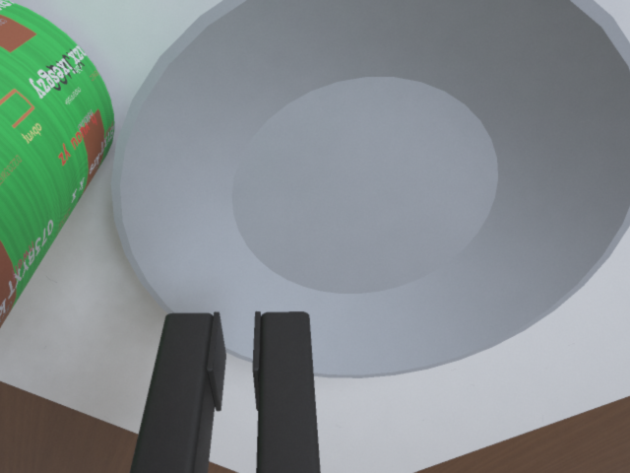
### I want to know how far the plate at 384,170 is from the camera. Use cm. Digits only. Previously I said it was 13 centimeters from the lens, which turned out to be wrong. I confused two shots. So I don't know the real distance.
17.1

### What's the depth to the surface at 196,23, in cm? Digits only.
11.4

